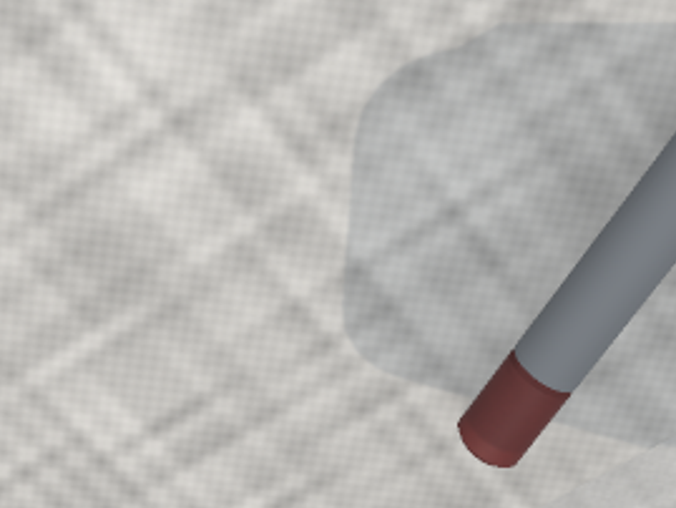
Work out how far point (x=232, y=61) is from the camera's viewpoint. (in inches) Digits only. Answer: 6.5
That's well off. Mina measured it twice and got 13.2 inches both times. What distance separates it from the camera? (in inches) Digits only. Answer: 13.2
